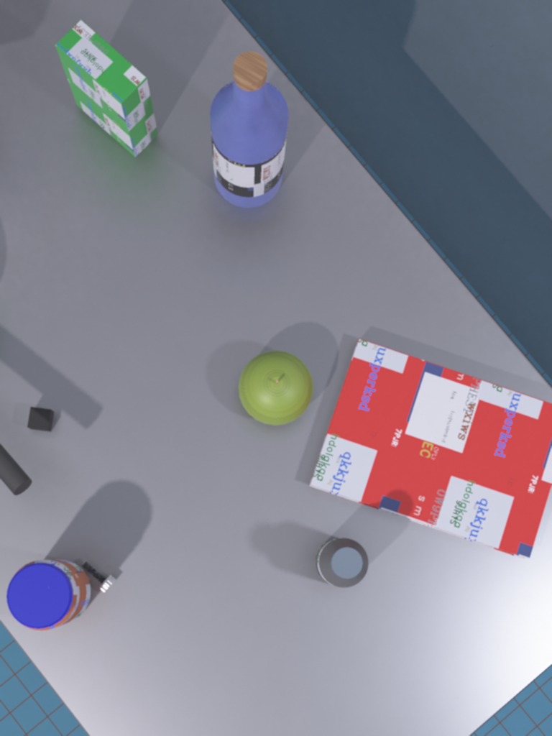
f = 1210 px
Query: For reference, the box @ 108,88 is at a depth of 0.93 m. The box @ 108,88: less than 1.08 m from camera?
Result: yes
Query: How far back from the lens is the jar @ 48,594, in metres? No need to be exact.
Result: 0.9 m
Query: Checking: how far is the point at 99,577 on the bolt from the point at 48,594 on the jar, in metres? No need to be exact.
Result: 0.1 m
